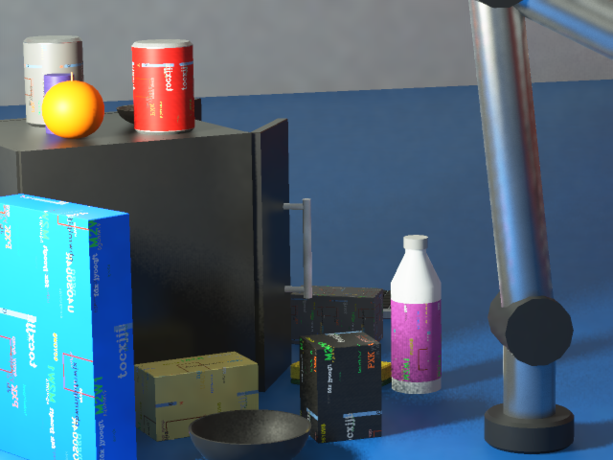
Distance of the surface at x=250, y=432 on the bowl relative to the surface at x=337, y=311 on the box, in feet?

1.6 feet

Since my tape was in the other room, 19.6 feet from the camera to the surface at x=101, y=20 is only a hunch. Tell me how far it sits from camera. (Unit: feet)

18.1 feet

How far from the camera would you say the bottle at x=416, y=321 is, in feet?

7.6 feet

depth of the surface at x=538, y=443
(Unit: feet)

6.8 feet

